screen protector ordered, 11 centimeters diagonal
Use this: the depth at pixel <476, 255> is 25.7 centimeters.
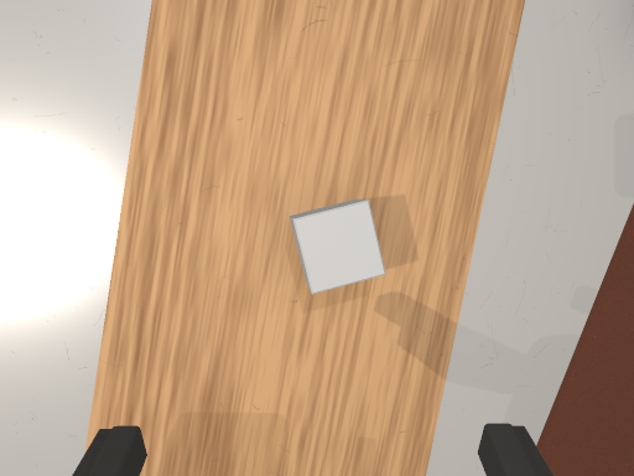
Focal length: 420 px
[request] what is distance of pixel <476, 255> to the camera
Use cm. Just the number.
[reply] 25.7
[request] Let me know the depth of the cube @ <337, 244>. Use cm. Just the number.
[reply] 20.7
